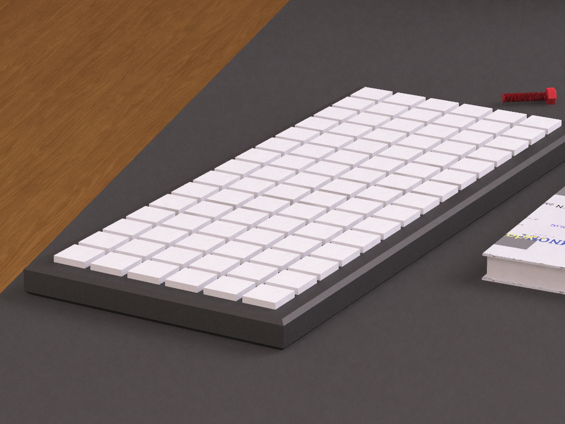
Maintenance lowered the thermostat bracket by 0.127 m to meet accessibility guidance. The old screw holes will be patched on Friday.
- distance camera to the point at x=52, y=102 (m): 3.864
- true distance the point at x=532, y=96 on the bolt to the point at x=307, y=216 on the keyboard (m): 0.249
